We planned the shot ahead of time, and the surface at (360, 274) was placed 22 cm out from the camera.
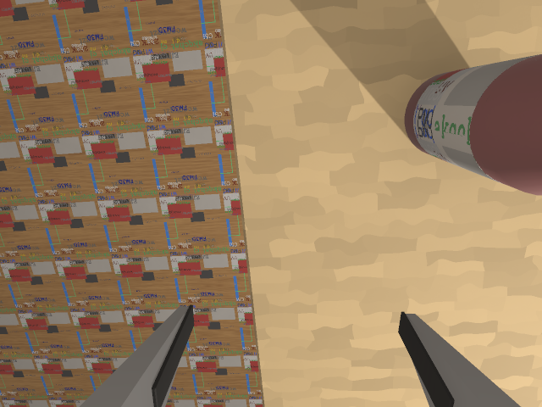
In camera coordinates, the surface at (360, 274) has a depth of 22 cm.
